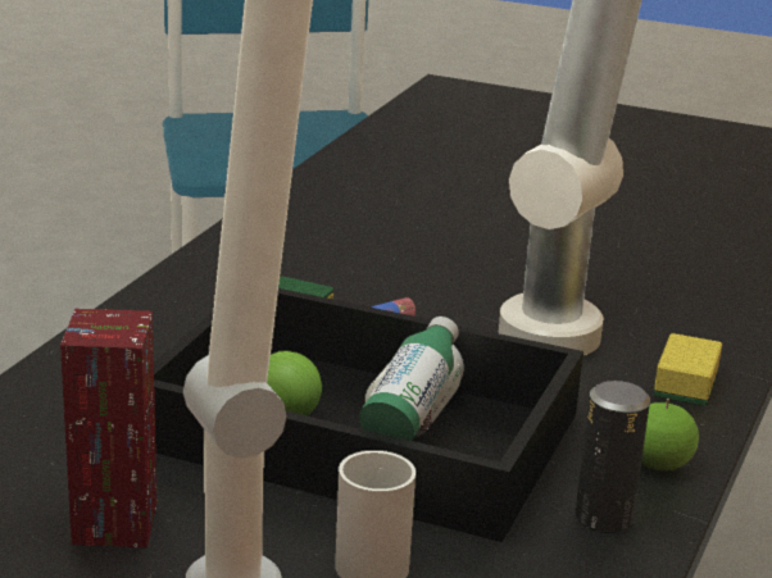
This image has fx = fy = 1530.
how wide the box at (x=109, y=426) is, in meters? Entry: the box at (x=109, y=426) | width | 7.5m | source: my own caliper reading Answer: I think there's been a mix-up: it looks like 0.08m, not 7.5m.
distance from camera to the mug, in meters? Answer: 1.28m
